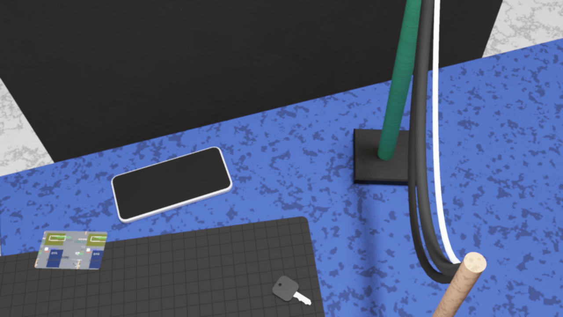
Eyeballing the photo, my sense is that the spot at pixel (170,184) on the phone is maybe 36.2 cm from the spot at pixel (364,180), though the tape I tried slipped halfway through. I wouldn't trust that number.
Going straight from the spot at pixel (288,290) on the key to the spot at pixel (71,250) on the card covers 29.3 cm.
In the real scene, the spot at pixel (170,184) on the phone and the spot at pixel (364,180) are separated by 26.9 cm, point to point.
